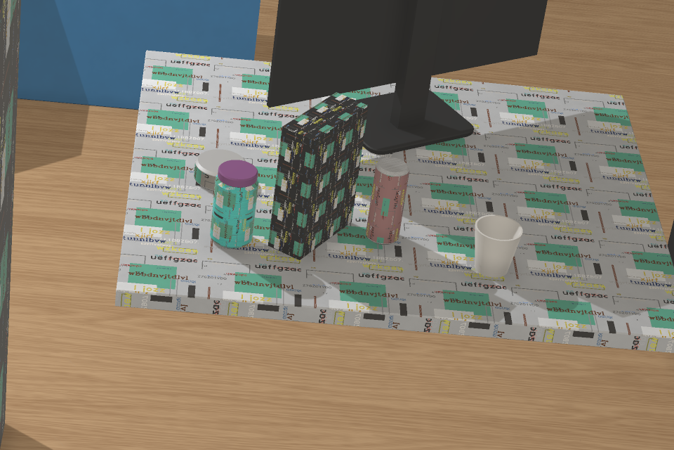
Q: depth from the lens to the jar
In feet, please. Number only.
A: 10
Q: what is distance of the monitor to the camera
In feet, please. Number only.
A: 11.2
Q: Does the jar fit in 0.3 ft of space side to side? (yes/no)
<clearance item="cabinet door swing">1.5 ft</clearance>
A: yes
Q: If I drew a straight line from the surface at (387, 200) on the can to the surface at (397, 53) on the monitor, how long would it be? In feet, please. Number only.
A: 1.3
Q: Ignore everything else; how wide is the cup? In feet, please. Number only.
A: 0.2
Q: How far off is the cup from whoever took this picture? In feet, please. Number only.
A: 10.1
